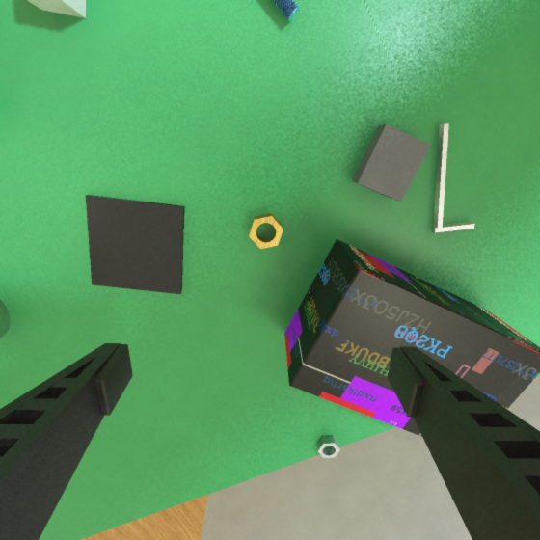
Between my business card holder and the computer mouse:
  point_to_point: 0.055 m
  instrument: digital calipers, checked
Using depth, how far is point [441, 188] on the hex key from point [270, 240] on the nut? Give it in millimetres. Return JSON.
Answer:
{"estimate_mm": 110}
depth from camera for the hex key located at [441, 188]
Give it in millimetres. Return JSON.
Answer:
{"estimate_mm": 198}
